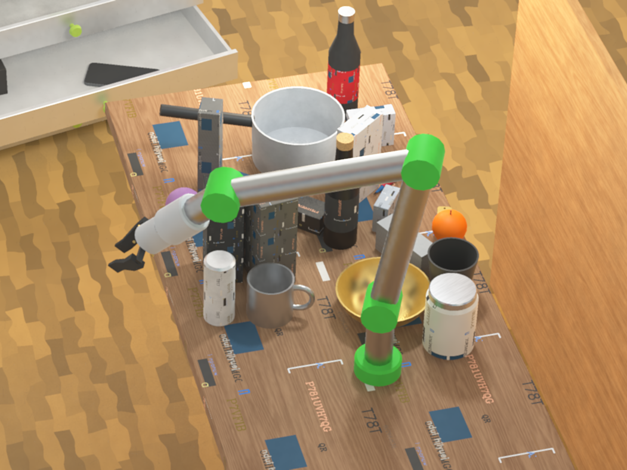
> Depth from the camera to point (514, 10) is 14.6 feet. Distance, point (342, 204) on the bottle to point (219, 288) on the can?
around 0.7 feet
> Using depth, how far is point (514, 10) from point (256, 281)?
around 4.7 feet
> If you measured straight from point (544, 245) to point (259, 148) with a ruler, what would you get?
around 1.6 feet
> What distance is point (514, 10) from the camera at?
14.6 feet
